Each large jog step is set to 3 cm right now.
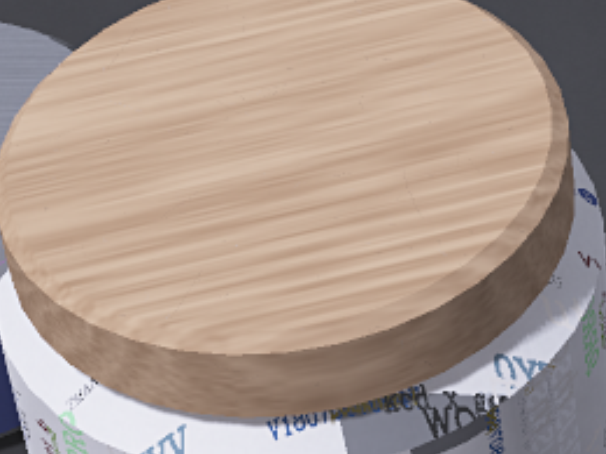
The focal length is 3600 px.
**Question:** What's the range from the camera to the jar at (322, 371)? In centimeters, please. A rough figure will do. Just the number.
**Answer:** 45

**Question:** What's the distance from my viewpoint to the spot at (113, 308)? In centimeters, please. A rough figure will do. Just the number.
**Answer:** 45

